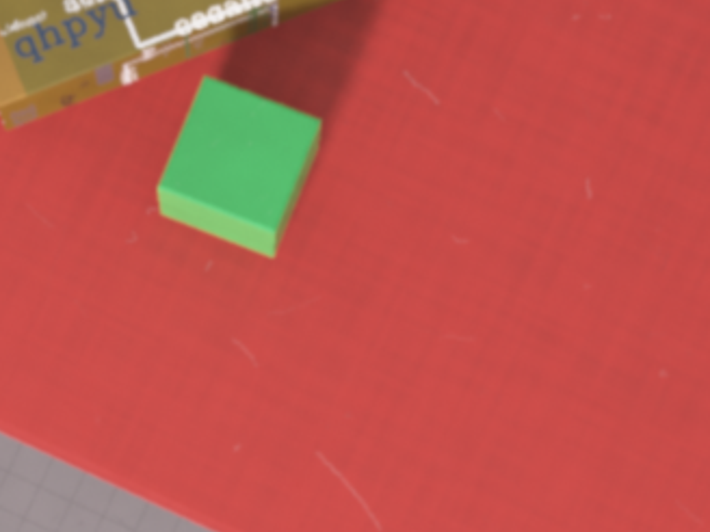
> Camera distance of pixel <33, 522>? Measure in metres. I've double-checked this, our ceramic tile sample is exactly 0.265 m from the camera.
Approximately 1.574 metres.
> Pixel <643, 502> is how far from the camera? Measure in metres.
0.978 metres from the camera.
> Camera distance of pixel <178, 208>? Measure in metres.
The camera is 0.969 metres from pixel <178, 208>.
